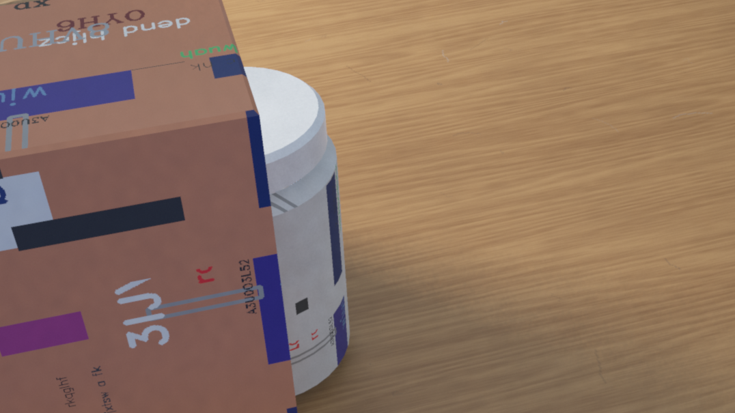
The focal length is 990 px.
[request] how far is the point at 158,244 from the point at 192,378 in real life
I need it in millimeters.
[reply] 35 mm
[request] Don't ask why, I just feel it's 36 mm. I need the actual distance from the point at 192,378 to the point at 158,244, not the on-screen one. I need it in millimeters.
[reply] 35 mm
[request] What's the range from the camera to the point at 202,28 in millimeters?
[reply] 191 mm
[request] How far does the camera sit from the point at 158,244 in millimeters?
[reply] 176 mm
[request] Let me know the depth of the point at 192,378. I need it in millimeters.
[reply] 198 mm
